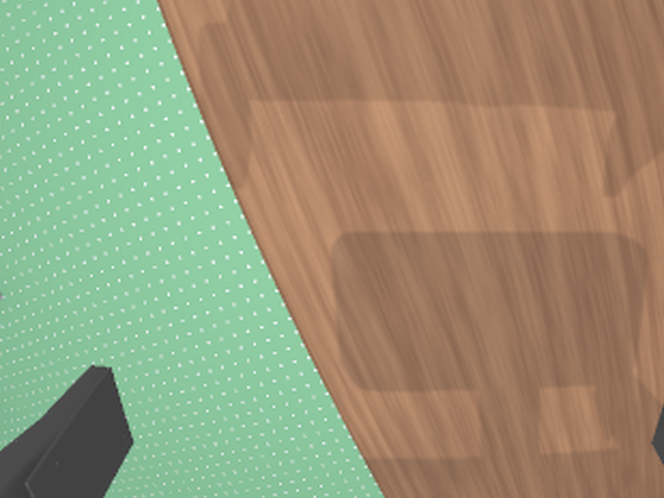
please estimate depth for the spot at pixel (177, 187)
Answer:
94.8 cm.
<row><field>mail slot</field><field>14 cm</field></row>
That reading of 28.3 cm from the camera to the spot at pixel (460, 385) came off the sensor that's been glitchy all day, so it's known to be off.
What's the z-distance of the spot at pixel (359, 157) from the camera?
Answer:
16.1 cm.
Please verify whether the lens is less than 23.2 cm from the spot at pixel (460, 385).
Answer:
Yes.
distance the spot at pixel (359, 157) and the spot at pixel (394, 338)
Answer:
6.2 cm.
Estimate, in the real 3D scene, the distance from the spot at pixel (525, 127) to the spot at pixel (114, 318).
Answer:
106.1 cm.
